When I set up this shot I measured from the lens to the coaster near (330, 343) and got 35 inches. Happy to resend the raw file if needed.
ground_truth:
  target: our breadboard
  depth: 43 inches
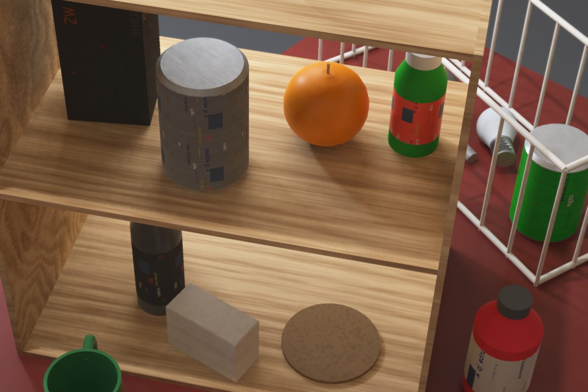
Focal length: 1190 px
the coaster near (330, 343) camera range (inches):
35
